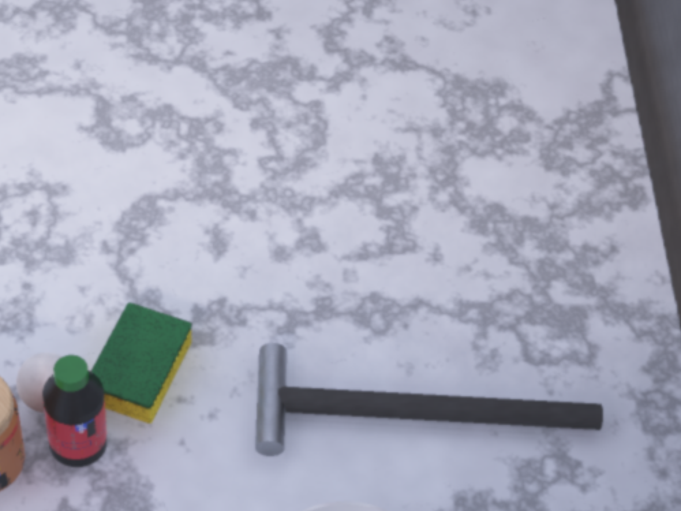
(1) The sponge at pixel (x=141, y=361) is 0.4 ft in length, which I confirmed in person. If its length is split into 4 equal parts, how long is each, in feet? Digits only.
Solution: 0.1
